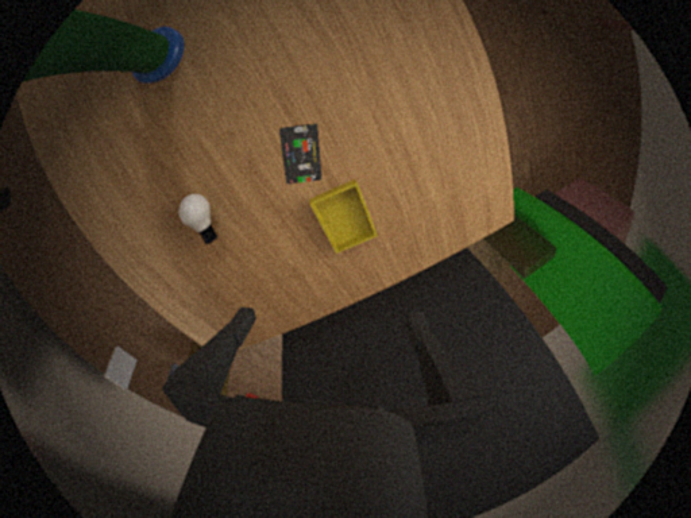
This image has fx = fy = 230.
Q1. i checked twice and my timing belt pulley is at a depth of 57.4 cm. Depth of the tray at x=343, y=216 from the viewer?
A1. 36.6 cm.

